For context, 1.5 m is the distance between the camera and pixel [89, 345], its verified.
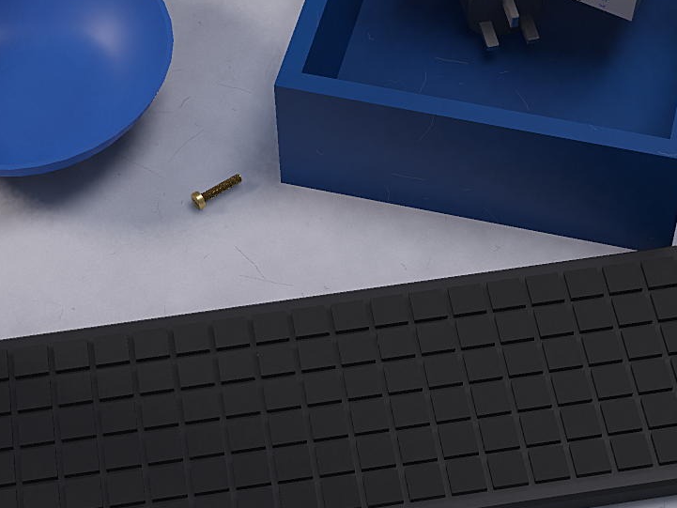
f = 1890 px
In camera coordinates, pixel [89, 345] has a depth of 1.5 m.
